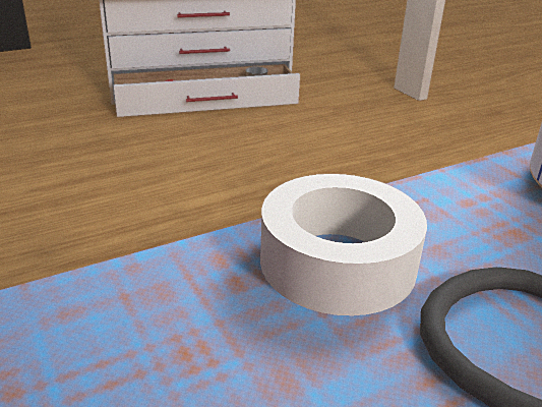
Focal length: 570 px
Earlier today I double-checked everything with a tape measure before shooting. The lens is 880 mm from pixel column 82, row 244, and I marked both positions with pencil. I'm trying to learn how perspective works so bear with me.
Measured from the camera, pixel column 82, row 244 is 880 mm away.
